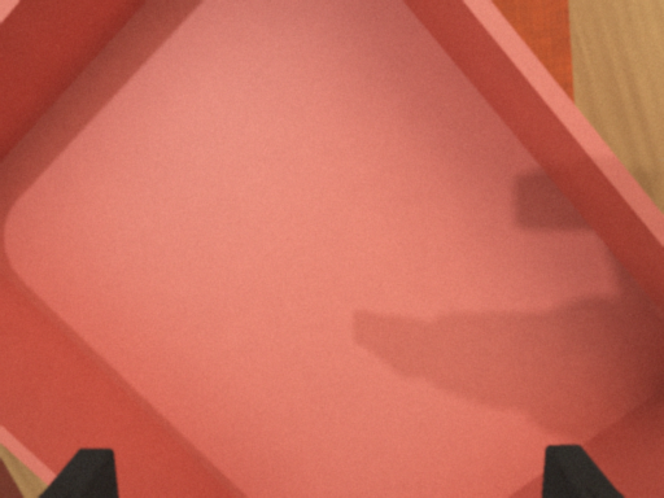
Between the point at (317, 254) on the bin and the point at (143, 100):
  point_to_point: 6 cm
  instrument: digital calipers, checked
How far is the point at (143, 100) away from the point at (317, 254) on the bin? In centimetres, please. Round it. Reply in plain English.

The answer is 6 cm.

